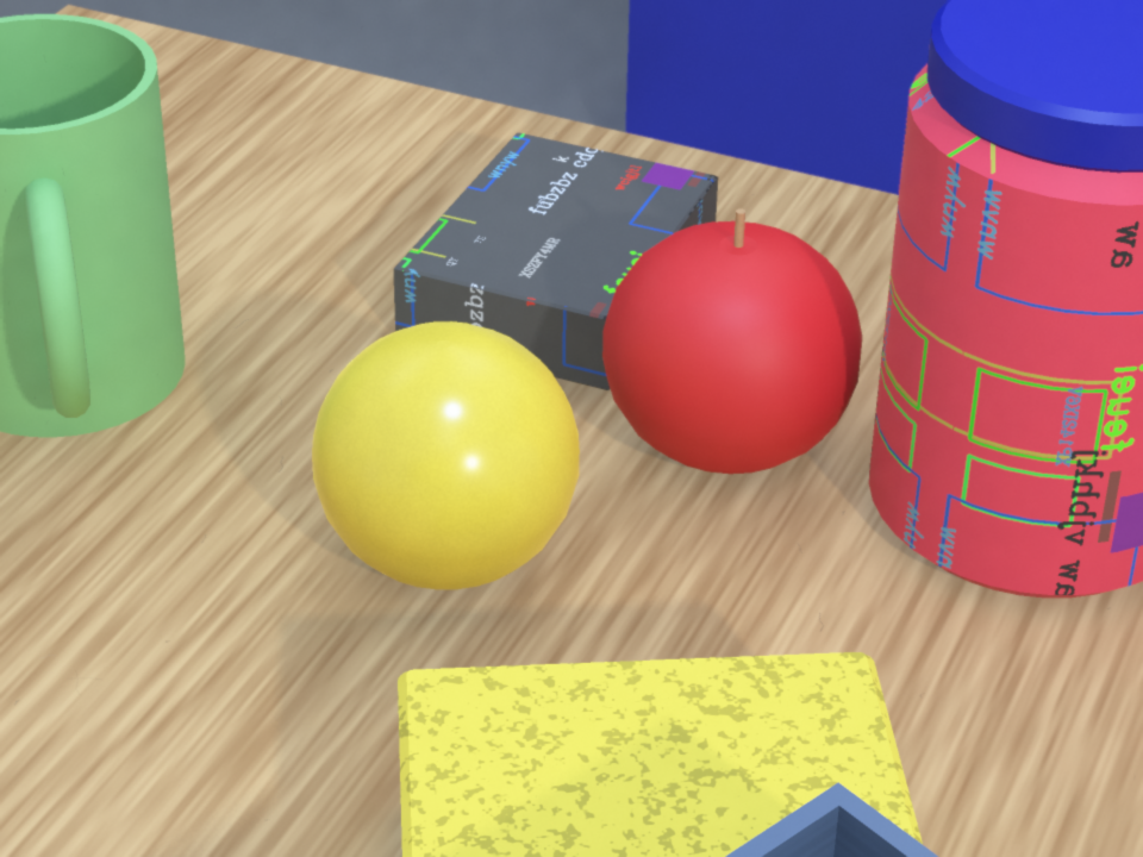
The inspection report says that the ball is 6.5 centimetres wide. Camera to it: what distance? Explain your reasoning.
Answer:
Actual span = 6.5 cm, as given
Edges: (312, 455), (579, 455)
Apparent span = 579 − 312 = 267 px
Focal length ≈ 2430 px
Distance = focal length × actual span ÷ apparent span = 2430 × 6.5 ÷ 267 = 59.2 cm
